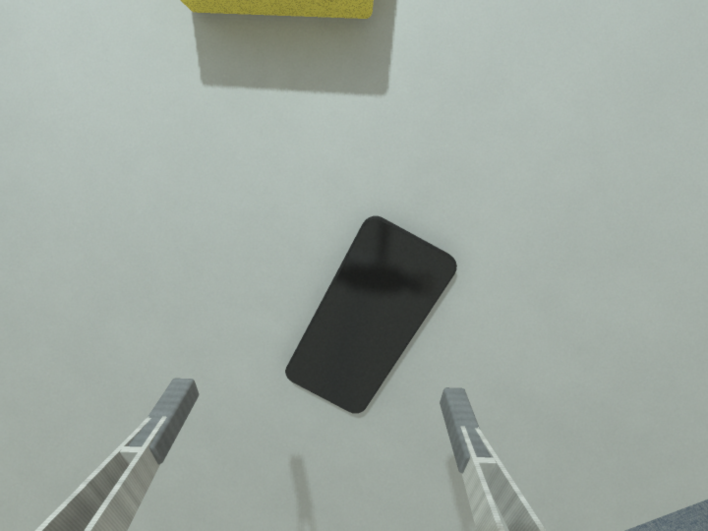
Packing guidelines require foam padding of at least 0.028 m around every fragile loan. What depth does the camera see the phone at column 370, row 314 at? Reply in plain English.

Measured from the camera, the phone at column 370, row 314 is 0.197 m away.

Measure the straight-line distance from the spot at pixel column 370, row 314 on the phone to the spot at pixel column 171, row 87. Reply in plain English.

A string stretched from the spot at pixel column 370, row 314 on the phone to the spot at pixel column 171, row 87 would measure 0.197 m.

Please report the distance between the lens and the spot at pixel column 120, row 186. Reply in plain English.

Along the camera's viewing axis, the spot at pixel column 120, row 186 is 0.202 m out.

